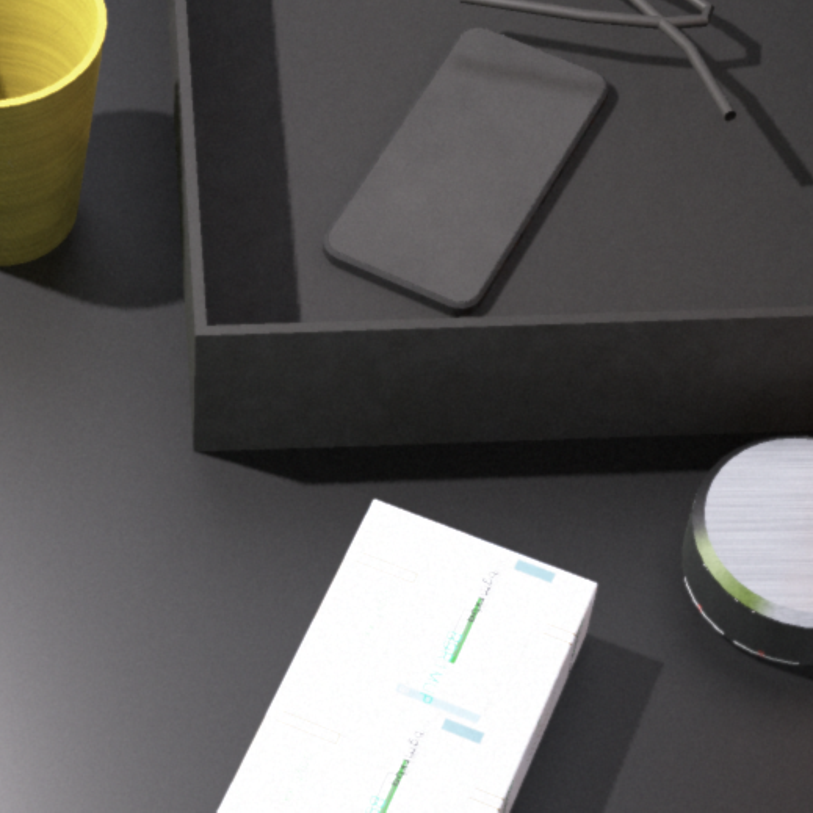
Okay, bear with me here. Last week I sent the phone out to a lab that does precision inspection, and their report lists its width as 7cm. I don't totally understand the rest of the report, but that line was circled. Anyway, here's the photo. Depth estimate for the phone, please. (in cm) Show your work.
True size ≈ 7.0 cm, as given
Endpoints: (398, 127), (537, 212)
Size in the image = √((537 - 398)² + (212 - 127)²) = 163 px
Focal length ≈ 2830 px
Depth = focal length × true size / size in the image = 2830 × 7.0 / 163 = 121.5 cm
